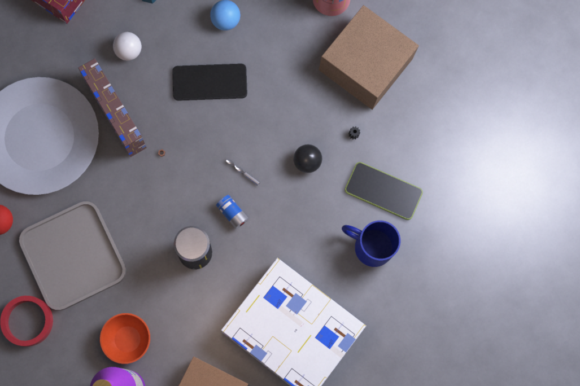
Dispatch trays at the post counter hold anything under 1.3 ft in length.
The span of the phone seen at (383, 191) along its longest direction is 0.5 ft.
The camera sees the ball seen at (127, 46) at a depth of 6.2 ft.
